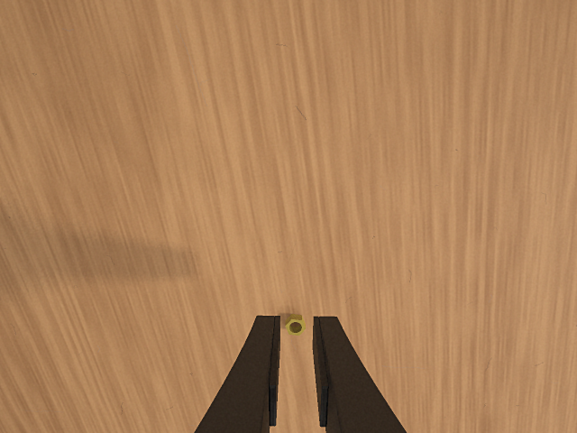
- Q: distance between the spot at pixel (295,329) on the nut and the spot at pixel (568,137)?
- 6.3 in.
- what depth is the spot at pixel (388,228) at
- 6.1 in.
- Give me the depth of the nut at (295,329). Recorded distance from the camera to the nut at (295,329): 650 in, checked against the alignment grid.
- It looks closer to 6.6 in, so I'd double-check that 650 in.
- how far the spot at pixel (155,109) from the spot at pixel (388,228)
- 4.8 in.
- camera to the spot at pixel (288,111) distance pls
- 5.4 in.
